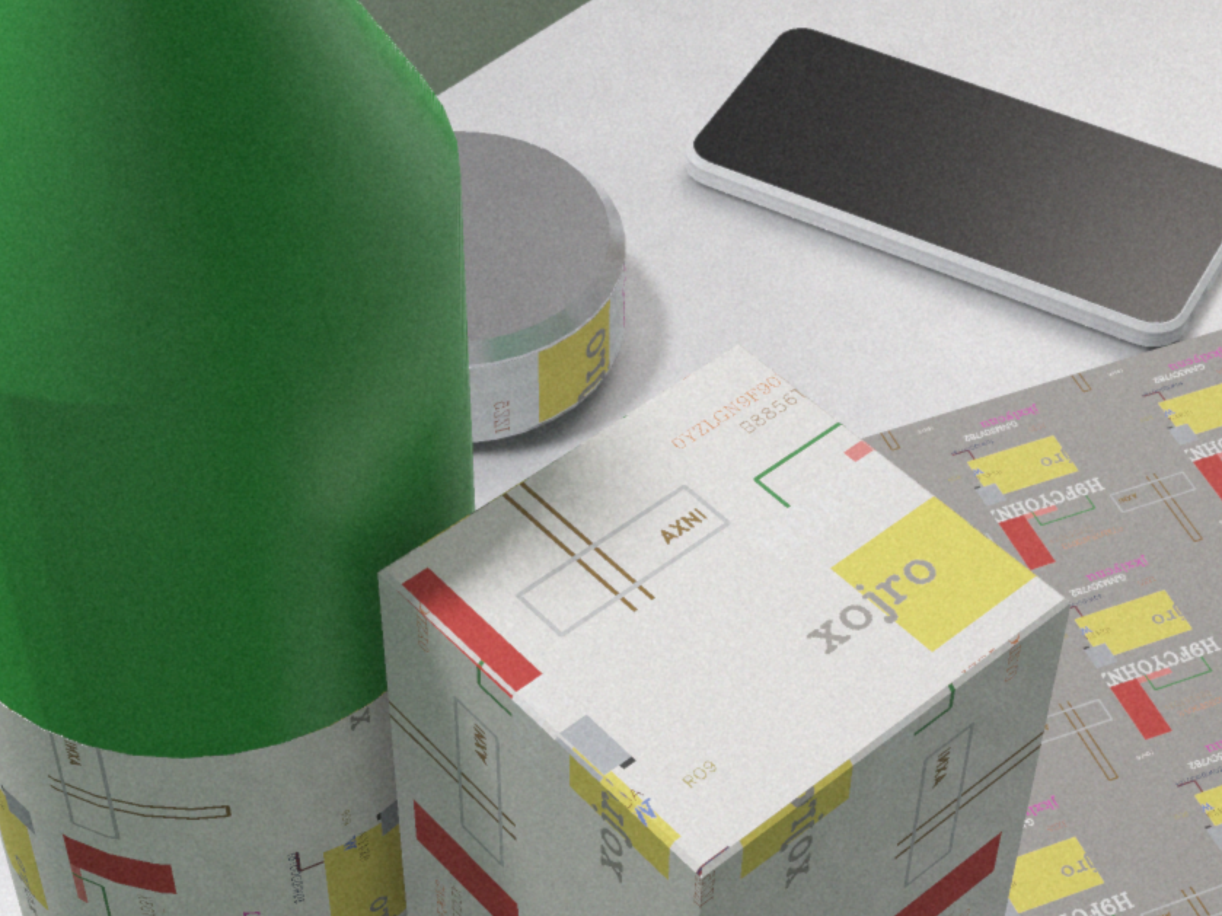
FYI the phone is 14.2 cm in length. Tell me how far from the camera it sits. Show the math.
Actual span ≈ 14.2 cm (your figure)
Endpoints: (730, 90), (1219, 270)
Span in pixels = √((1219 - 730)² + (270 - 90)²) = 521 px
Focal length ≈ 2660 px
Depth = focal length · actual span / span in pixels = 2660 · 14.2 / 521 = 72.5 cm
